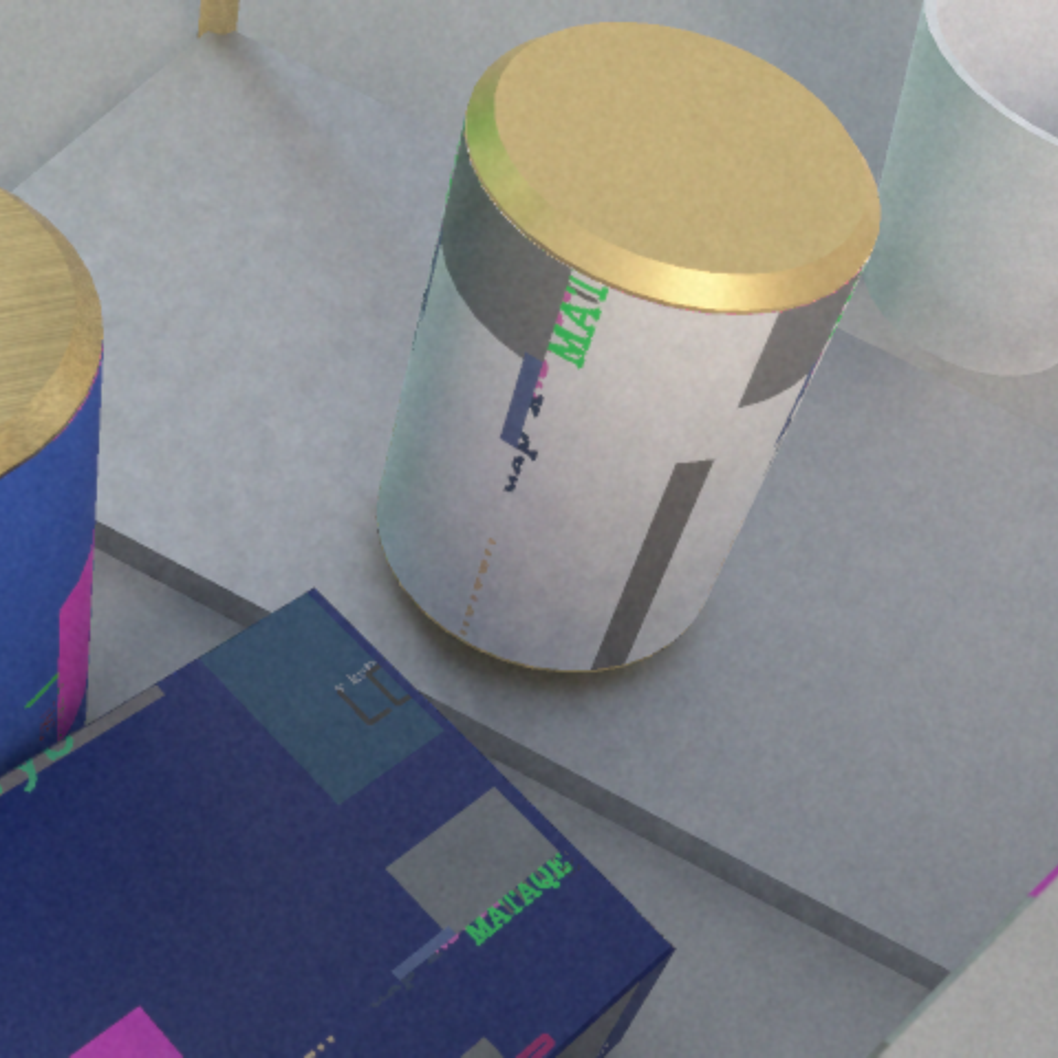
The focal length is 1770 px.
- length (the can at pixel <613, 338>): 125 millimetres.
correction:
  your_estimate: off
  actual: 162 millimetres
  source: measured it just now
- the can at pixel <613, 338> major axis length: 162 millimetres.
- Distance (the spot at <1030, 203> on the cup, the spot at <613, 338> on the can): 220 millimetres.
